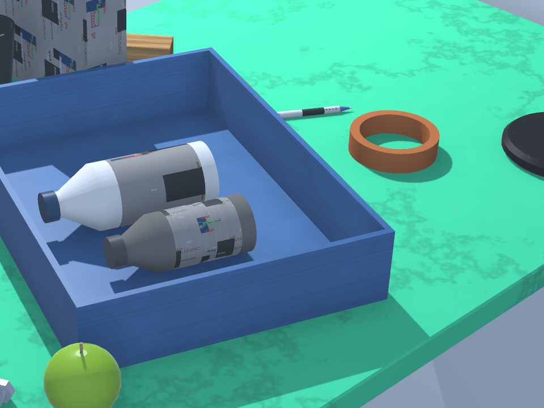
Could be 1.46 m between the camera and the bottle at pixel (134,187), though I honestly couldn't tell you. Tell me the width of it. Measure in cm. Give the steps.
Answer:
Distance from the camera ≈ 131.1 cm
Opposite edges: (121, 156), (134, 221)
Size in pixels = √((134 − 121)² + (221 − 156)²) = 66 px
Focal length ≈ 1350 px
True size = distance from the camera × size in pixels / focal length = 131.1 × 66 / 1350 = 6.4 cm
